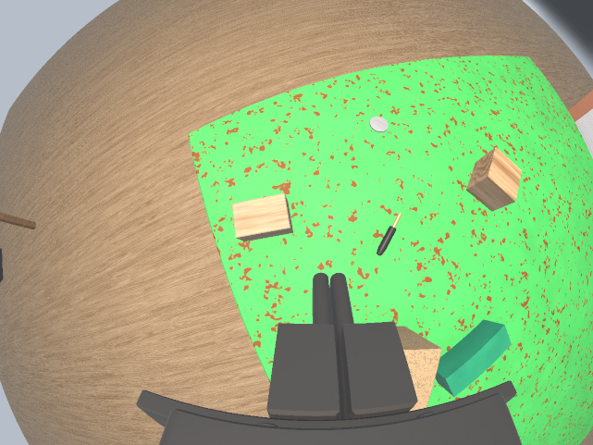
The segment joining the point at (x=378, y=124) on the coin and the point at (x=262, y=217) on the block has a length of 0.172 m.
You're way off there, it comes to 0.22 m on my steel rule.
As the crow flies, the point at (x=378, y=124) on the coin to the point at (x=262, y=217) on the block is 0.22 m.
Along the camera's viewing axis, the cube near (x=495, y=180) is 0.237 m out.
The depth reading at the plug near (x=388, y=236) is 0.284 m.
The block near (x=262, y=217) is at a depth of 0.273 m.
